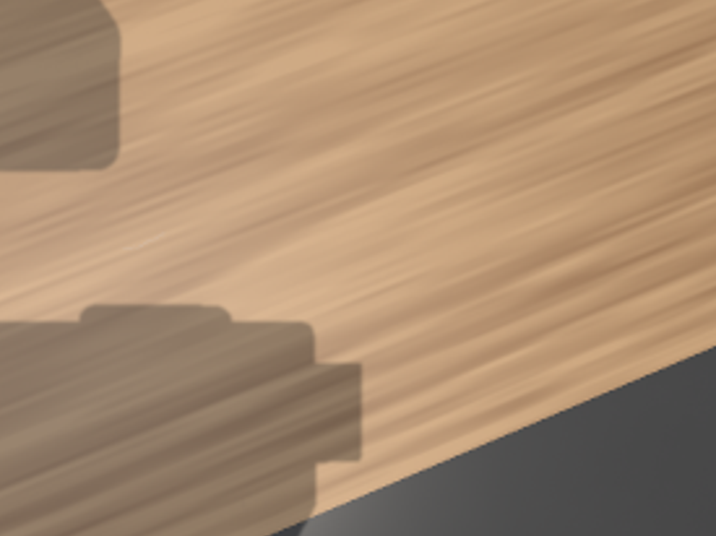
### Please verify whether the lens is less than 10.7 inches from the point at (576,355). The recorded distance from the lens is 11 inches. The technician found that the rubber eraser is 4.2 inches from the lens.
No

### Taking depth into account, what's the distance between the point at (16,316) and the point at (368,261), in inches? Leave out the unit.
3.9

